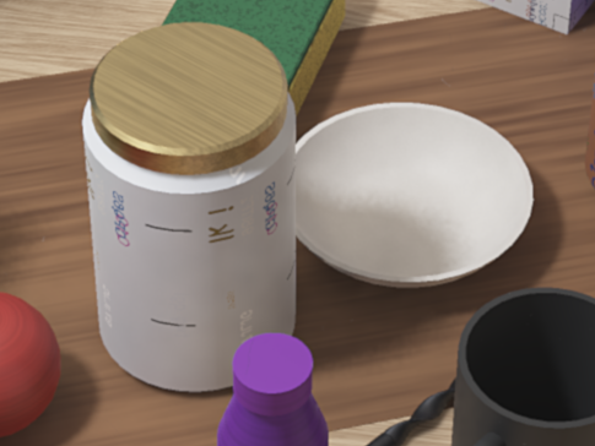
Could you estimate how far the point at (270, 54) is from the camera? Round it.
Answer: 101 centimeters
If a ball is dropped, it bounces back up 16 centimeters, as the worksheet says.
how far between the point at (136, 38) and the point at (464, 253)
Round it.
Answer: 21 centimeters
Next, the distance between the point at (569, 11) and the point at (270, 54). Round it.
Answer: 27 centimeters
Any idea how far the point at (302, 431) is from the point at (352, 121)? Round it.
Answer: 28 centimeters
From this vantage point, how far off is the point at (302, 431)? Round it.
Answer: 91 centimeters
